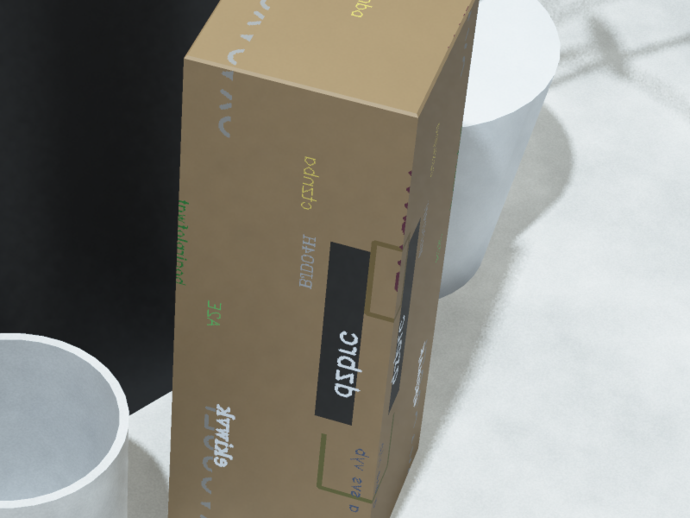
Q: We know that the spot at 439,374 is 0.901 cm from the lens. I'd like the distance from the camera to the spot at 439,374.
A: Roughly 0.901 m. The 0.901 cm figure must have the wrong number or unit.
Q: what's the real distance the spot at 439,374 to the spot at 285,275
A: Around 0.177 m
